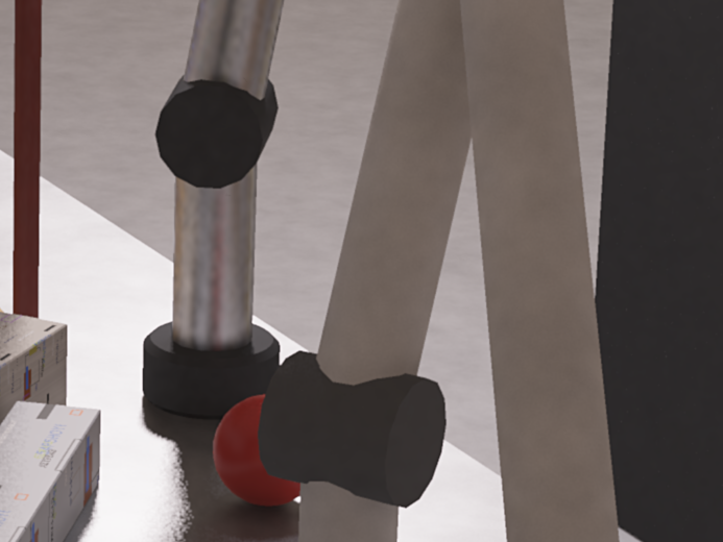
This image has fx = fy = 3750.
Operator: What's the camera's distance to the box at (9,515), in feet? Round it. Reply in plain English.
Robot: Its depth is about 6 feet.
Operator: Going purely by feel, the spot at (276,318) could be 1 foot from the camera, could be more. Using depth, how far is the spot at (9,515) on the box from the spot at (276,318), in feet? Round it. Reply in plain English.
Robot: approx 9 feet
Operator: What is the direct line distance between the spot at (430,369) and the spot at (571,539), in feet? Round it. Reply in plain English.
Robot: That's roughly 9 feet.
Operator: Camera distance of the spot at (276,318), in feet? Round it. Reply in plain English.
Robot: Maybe 15 feet.
